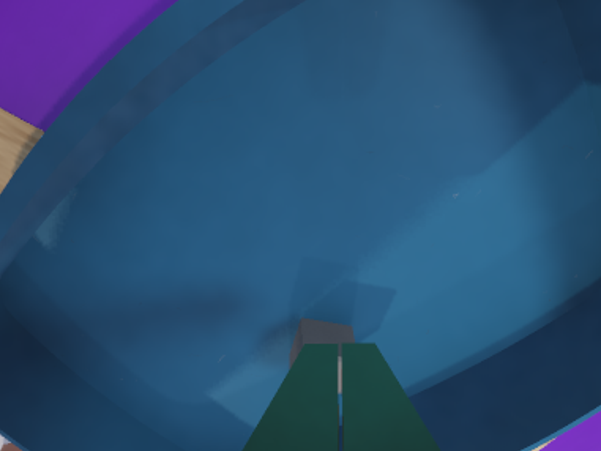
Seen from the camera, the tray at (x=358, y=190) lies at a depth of 4 inches.
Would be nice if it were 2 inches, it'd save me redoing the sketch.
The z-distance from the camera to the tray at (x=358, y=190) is 4 inches.
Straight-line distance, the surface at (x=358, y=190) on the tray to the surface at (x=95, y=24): 4 inches.
